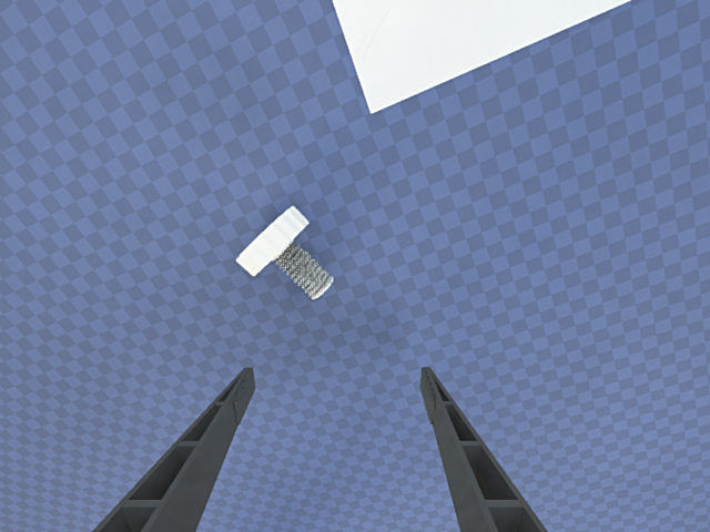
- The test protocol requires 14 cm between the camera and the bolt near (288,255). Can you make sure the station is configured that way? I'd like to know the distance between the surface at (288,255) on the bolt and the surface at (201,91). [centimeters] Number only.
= 9
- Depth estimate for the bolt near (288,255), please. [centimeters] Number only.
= 14.3
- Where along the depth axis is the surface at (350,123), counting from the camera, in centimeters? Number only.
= 14.6
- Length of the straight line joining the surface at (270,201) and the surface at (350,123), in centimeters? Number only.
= 5.7
